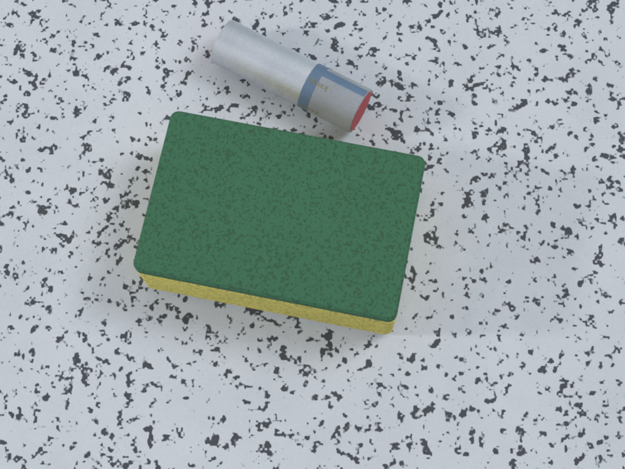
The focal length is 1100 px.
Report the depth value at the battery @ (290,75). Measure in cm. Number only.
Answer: 47.5
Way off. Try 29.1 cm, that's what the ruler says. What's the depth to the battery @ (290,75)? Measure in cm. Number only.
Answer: 29.1
